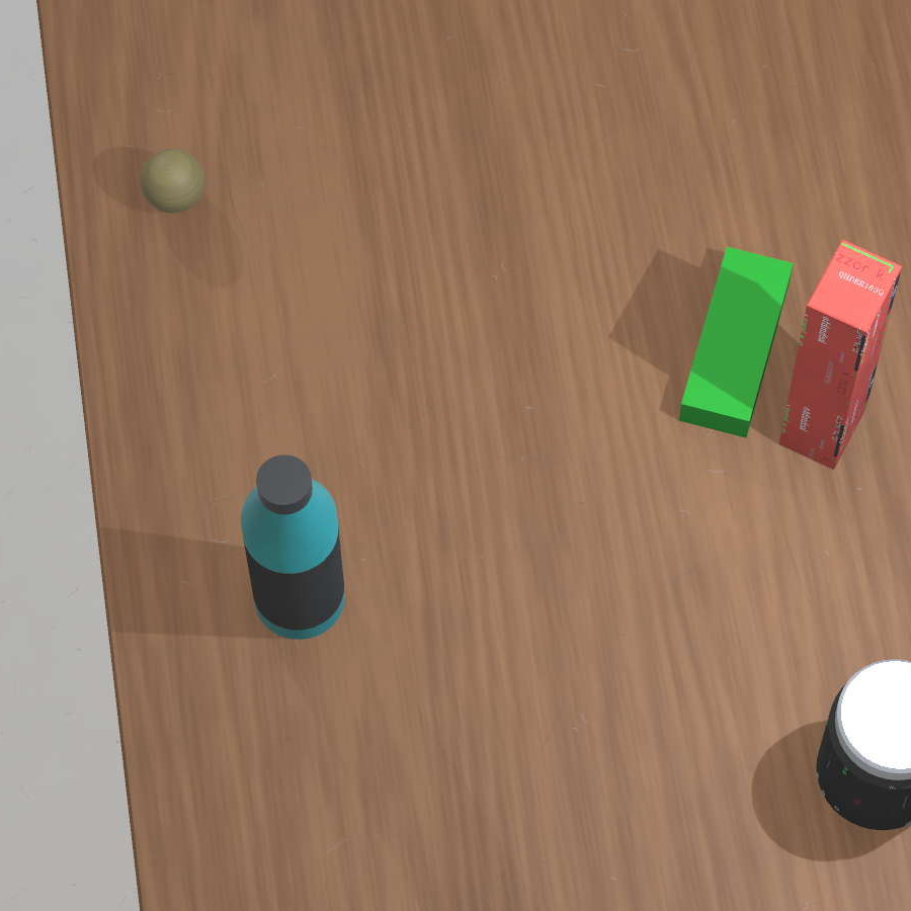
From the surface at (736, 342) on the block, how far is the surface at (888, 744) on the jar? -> 0.3 metres
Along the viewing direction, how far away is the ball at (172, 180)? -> 1.96 metres
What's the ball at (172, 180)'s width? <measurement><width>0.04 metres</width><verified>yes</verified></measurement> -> 0.04 metres
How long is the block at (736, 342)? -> 0.12 metres
